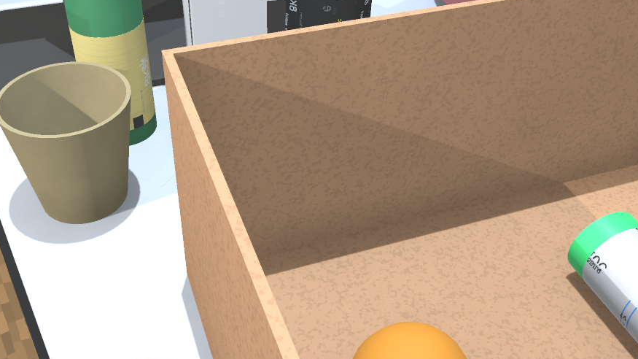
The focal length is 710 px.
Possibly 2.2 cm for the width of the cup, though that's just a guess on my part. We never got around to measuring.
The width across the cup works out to 7.5 cm.
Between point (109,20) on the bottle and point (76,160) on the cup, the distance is 10.8 cm.
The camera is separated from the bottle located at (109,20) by 49.6 cm.
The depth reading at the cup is 45.1 cm.
